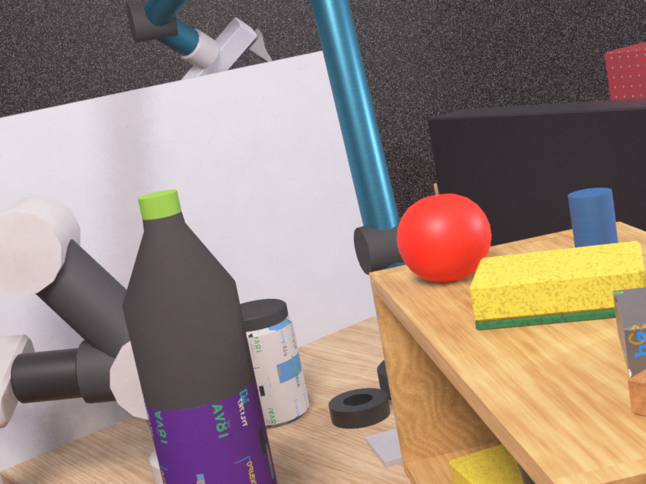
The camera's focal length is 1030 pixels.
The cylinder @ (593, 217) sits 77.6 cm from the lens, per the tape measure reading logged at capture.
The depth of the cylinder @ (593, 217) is 77.6 cm.
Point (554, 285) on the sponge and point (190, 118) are 67.4 cm apart.
